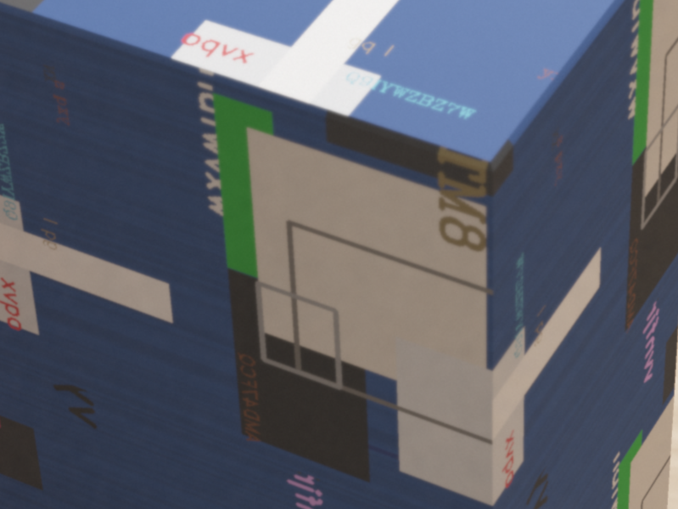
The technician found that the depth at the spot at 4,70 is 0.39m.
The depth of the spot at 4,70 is 0.39m.
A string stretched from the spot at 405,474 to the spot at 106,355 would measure 0.05m.
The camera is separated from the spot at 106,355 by 0.42m.
